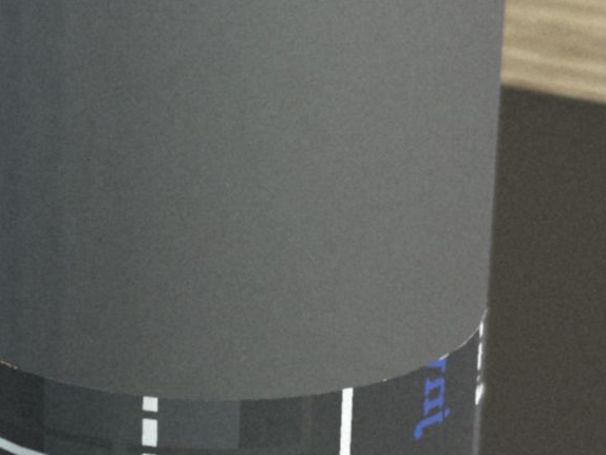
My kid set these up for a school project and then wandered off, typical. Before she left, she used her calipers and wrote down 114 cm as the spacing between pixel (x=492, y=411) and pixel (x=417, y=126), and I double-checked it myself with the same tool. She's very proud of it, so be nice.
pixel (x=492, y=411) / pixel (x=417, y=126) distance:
114 cm
